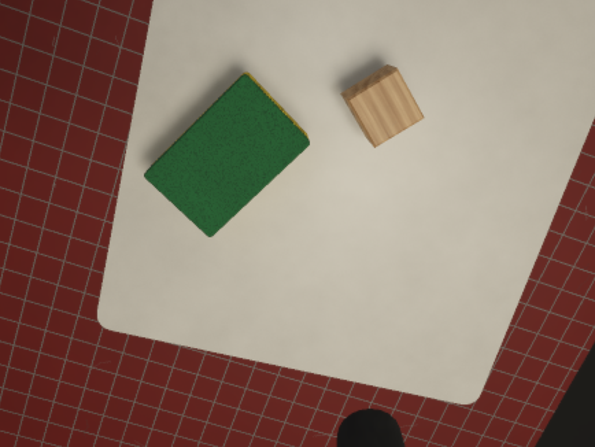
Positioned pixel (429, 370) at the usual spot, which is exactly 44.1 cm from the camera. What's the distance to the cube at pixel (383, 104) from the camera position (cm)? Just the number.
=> 34.2
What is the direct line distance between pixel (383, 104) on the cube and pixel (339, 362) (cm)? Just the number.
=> 19.8
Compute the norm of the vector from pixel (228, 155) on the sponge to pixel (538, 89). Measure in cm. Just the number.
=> 20.4
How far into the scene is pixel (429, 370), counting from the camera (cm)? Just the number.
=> 44.1
